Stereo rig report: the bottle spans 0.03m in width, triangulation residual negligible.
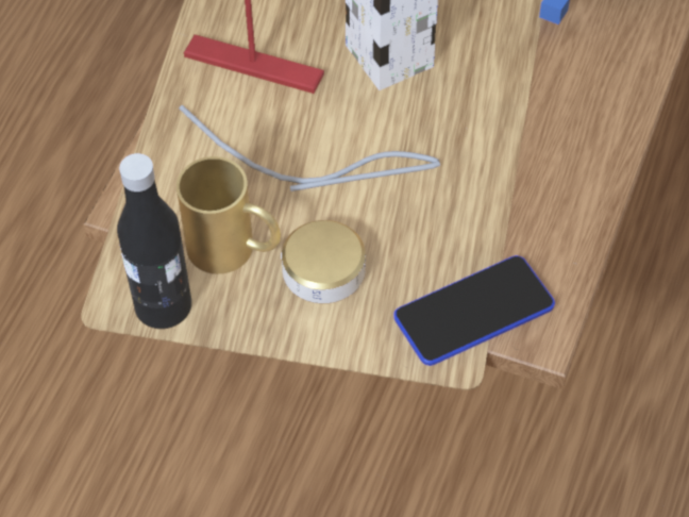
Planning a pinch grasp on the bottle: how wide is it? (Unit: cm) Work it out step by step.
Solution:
Physical size ≈ 3.0 cm (given)
No estimate is needed, so the answer is 3.0 cm.
